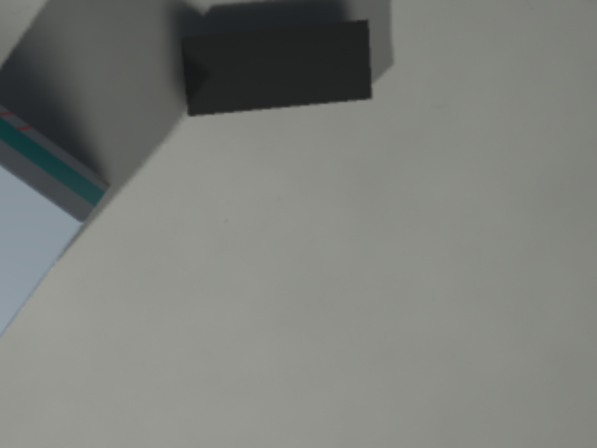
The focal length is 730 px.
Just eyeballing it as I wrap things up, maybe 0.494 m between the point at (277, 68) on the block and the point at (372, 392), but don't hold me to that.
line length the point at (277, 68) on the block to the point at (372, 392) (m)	0.15
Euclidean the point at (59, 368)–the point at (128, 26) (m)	0.149
